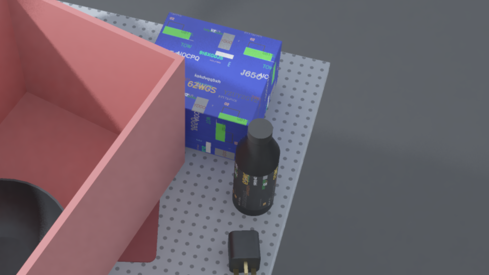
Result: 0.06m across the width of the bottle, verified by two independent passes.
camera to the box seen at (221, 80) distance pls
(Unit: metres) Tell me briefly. That's 1.47m.
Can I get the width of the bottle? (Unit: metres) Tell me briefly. The stated value is 0.06m.
